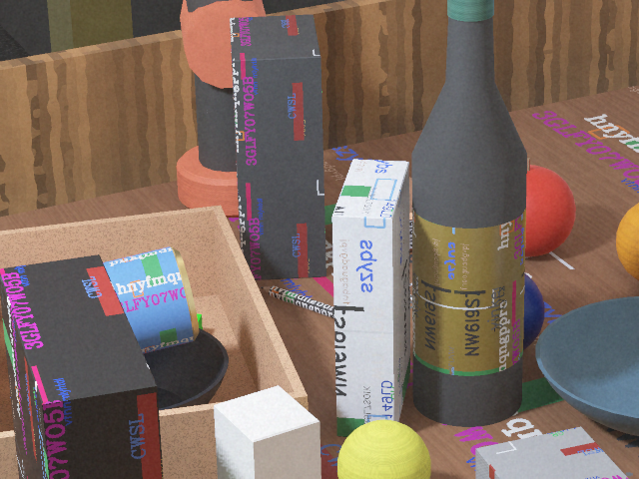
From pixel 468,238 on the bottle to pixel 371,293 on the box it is 0.07 m.
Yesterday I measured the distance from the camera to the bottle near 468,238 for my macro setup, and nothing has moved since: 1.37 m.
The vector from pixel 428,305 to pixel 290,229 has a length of 0.25 m.
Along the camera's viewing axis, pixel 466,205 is 1.36 m out.
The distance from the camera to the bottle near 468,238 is 1.37 m.
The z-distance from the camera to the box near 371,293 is 1.37 m.
